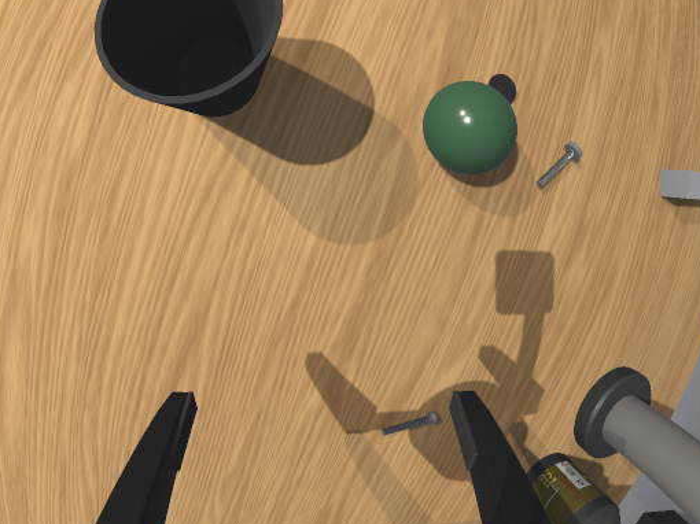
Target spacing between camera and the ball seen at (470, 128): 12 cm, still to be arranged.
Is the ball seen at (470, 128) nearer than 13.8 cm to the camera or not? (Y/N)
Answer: N.
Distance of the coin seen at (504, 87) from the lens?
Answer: 26 cm.
